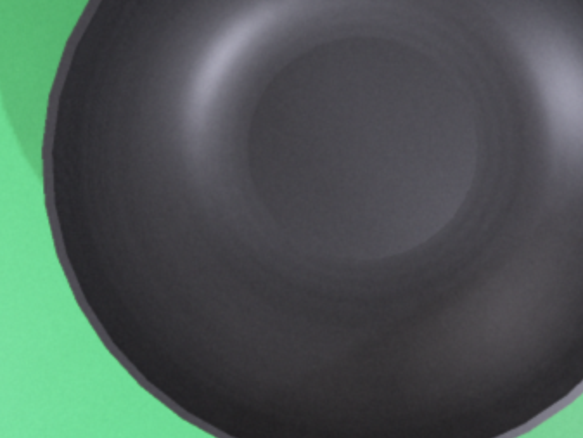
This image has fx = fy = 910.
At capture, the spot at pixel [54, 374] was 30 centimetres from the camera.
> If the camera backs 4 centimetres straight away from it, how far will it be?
34 centimetres
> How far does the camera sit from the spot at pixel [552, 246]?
26 centimetres
